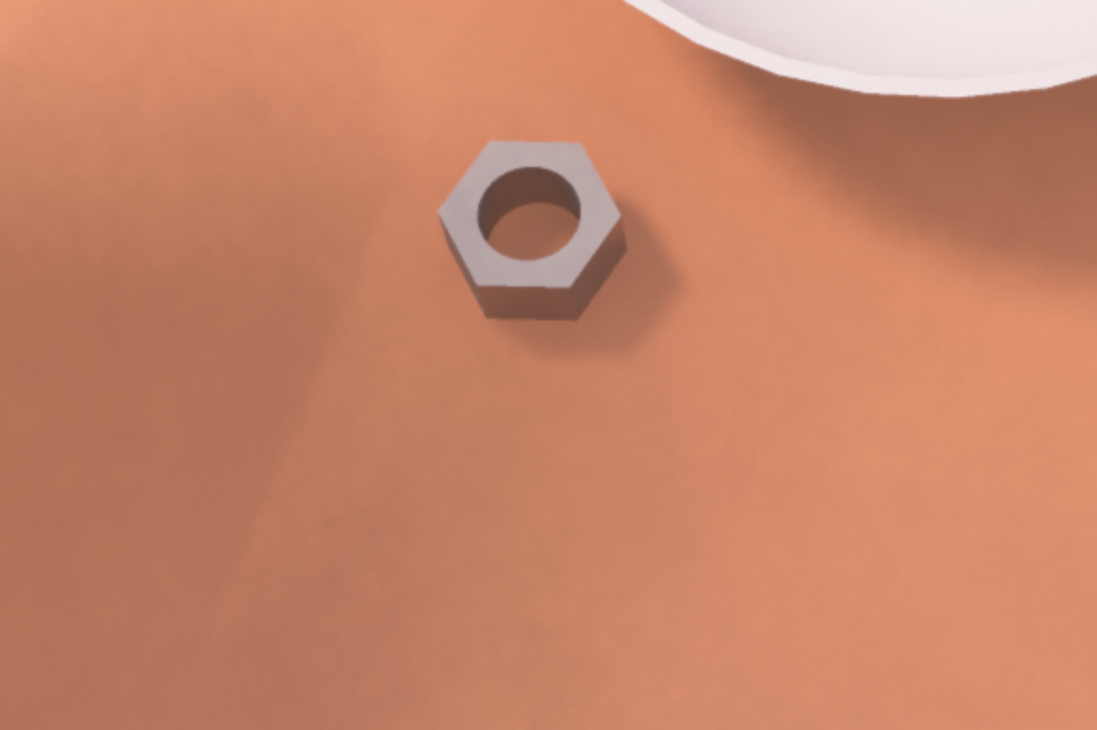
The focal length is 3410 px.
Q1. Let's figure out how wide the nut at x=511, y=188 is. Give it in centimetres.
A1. ~2.6 cm

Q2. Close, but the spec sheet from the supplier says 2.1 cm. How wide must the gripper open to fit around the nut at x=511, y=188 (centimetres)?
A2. 2.1 cm

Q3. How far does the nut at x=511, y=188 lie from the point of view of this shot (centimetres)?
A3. ~44.5 cm

